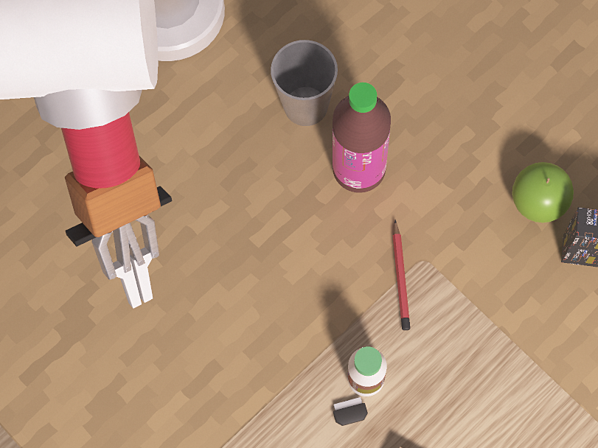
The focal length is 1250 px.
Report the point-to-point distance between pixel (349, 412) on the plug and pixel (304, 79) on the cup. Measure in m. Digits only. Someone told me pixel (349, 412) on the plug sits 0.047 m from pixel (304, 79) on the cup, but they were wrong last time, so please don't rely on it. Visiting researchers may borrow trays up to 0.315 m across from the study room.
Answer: 0.419
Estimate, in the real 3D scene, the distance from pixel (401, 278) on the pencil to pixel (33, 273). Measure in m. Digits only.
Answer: 0.44
